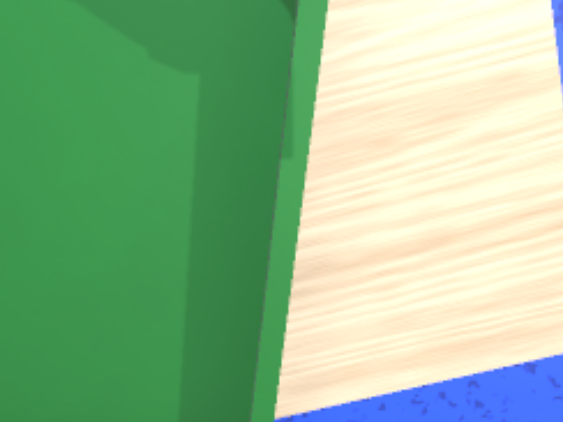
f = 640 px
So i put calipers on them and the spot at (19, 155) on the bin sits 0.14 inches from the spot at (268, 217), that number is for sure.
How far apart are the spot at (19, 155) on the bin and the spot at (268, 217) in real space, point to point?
That 0.14 inches doesn't fit this picture. I'd estimate 3.9 inches.
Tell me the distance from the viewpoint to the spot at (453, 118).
Roughly 9.8 inches from the viewpoint.
